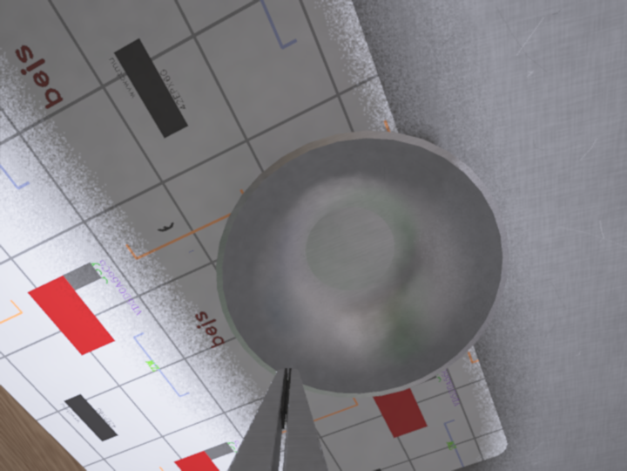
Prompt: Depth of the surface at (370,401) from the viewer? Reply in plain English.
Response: About 23.9cm from the camera.

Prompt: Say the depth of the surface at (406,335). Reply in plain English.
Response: It's 18.9cm away.

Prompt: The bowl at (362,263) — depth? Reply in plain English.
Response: Around 19.7cm.

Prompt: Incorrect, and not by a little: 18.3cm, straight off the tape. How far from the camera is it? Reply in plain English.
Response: I'll go with the given 18.3cm.

